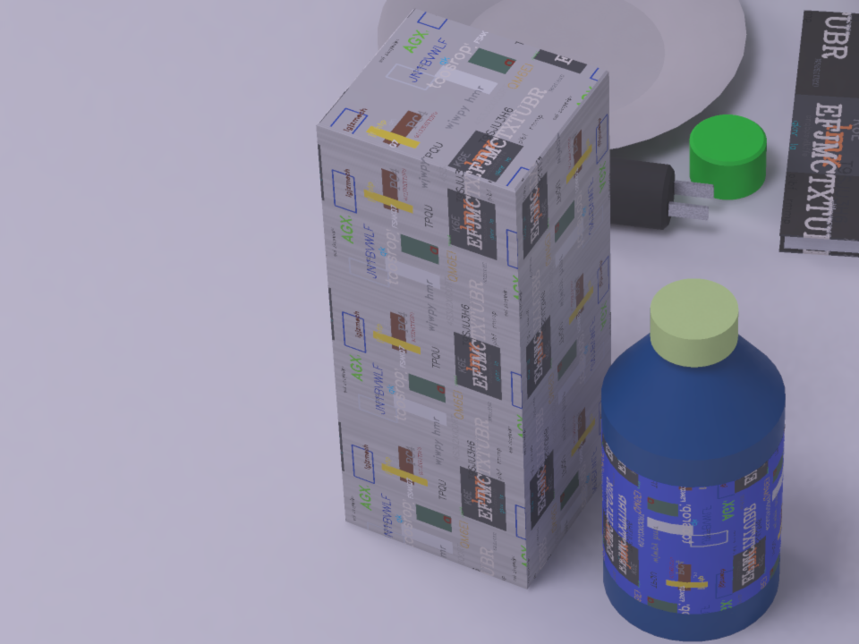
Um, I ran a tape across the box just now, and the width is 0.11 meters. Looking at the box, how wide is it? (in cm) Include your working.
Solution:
Real size = 11.0 cm (given)
Answer: 11.0 cm
